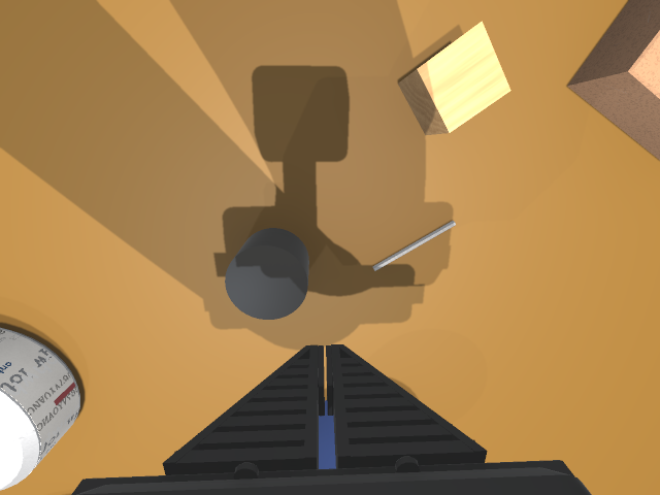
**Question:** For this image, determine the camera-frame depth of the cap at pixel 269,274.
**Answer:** 4.9 inches

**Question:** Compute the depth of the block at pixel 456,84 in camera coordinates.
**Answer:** 4.2 inches

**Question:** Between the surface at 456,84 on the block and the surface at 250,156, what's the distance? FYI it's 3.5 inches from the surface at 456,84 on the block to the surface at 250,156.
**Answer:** 3.5 inches

